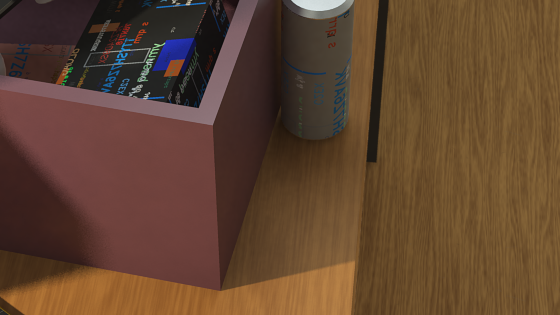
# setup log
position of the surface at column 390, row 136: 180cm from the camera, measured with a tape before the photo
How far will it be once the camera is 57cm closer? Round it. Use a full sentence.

It works out to 123cm.

